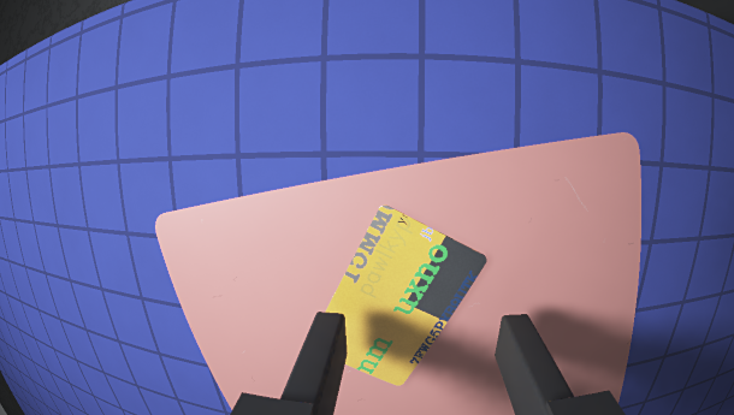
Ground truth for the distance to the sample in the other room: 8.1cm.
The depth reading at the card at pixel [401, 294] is 15.6cm.
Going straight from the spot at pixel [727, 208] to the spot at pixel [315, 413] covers 23.7cm.
